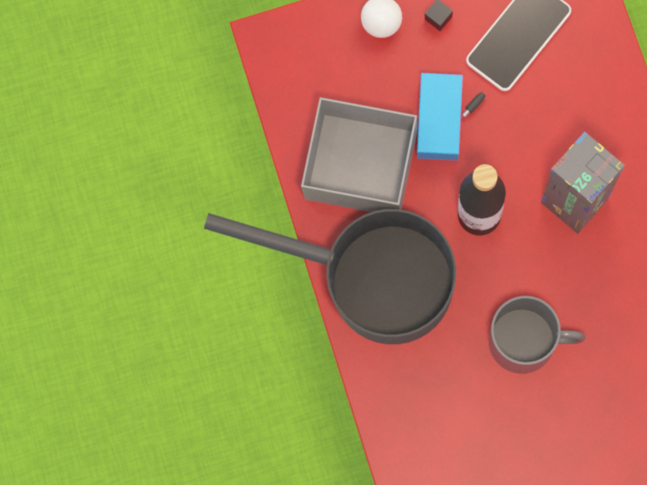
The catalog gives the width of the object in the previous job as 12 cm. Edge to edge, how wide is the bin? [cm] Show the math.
Depth ≈ 241.3 cm
Edges: (309, 147), (409, 166)
Size in pixels = √((409 − 309)² + (166 − 147)²) = 102 px
Focal length ≈ 1760 px
Physical size = depth × size in pixels / focal length = 241.3 × 102 / 1760 = 14.0 cm
